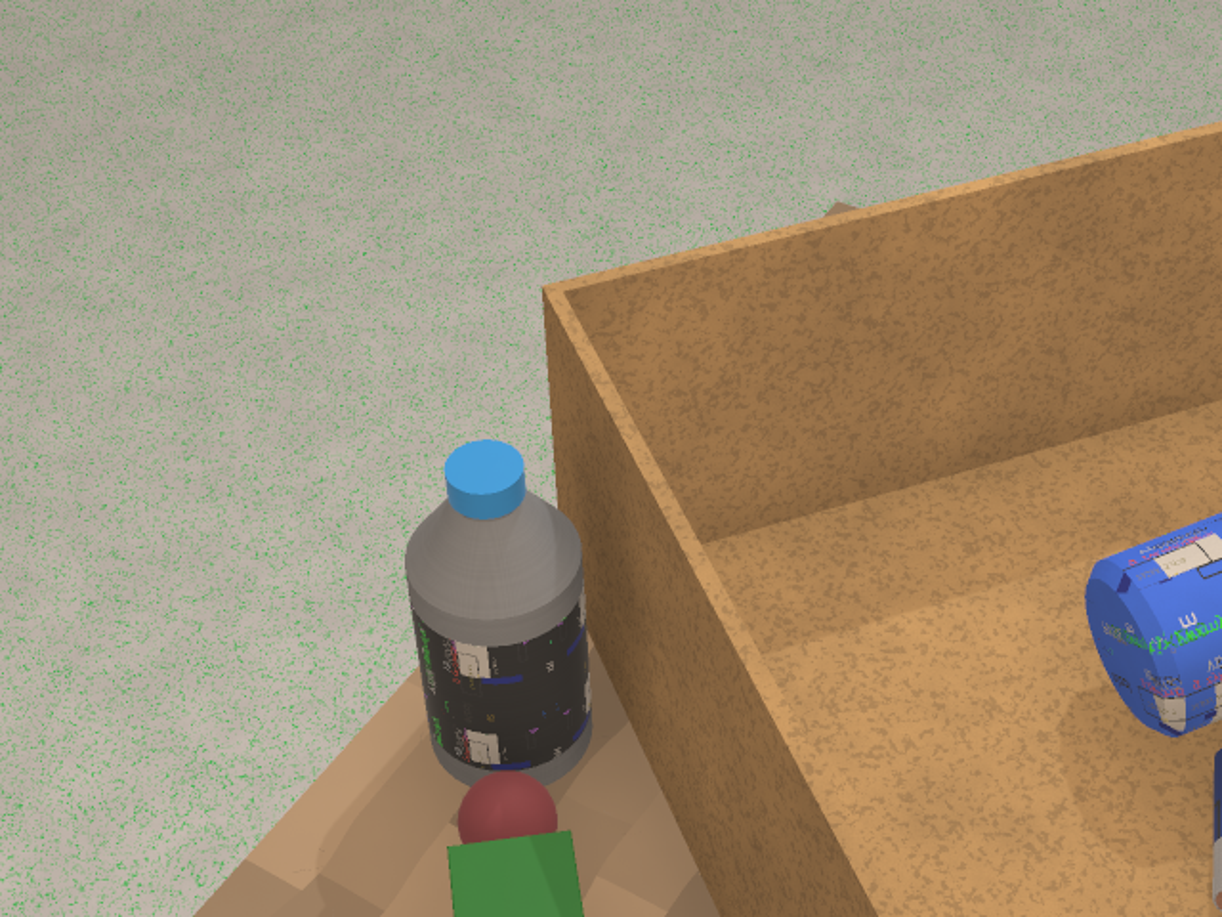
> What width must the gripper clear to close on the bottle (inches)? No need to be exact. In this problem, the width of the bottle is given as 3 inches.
3 inches, going by the figure you gave.
